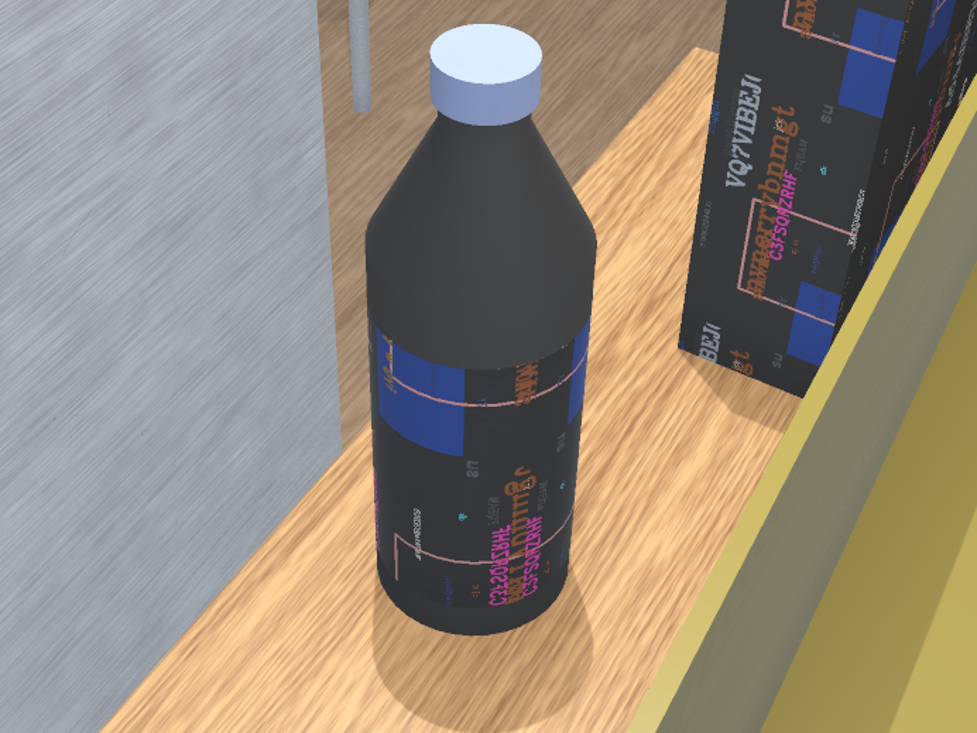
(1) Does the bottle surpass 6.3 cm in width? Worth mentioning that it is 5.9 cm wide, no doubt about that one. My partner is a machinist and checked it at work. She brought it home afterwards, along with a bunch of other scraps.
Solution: No
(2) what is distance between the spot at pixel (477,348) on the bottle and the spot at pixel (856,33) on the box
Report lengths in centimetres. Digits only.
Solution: 16
